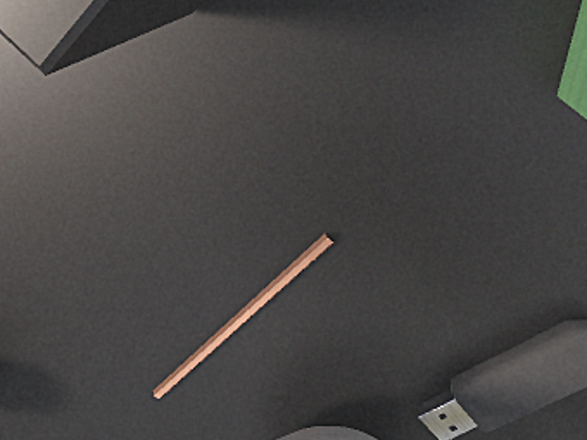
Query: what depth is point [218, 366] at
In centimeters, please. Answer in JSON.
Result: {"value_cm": 15}
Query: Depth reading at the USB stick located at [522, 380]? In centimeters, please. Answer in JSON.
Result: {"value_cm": 13.2}
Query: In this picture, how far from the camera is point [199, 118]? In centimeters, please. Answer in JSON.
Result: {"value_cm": 12.1}
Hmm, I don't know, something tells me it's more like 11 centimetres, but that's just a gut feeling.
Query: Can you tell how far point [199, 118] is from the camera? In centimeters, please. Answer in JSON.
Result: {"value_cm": 12.1}
